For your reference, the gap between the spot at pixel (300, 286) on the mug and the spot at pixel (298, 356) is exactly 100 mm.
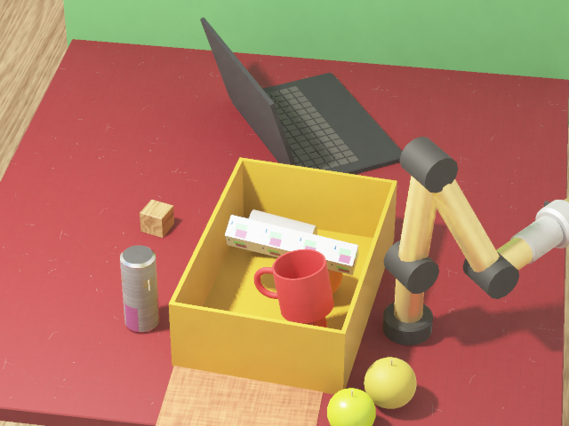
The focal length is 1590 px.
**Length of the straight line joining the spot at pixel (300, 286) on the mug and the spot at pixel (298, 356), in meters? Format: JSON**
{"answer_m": 0.1}

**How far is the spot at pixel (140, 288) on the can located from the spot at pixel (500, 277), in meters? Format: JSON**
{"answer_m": 0.52}

